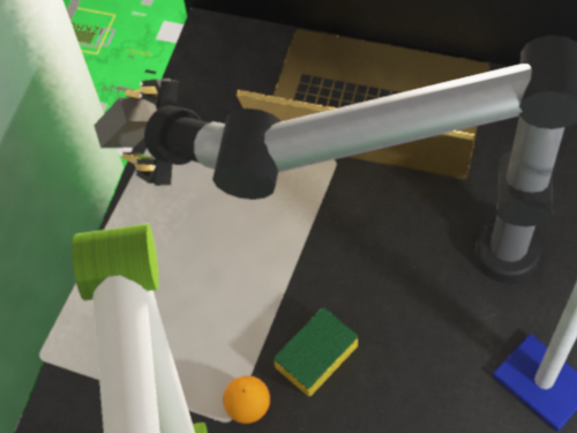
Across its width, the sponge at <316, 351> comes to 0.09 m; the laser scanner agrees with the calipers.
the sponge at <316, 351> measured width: 0.09 m
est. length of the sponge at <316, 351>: 0.13 m
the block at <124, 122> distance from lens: 1.62 m
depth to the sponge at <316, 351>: 1.75 m
